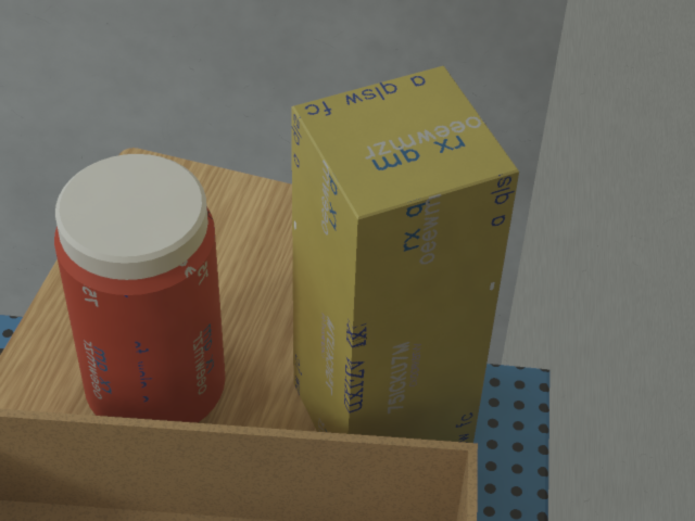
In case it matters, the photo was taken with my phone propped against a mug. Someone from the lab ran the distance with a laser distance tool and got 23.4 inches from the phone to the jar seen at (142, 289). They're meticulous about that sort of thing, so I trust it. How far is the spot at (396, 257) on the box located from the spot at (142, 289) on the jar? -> Approx. 4.7 inches
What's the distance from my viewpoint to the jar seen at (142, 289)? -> 23.4 inches
